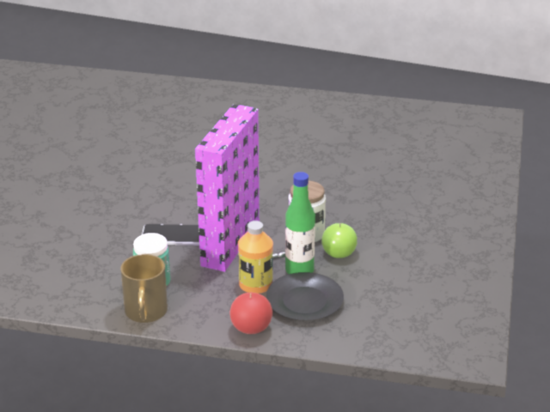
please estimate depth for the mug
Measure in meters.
roughly 2.25m
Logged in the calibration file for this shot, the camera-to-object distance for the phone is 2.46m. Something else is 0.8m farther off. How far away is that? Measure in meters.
3.26m
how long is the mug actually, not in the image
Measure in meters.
roughly 0.13m
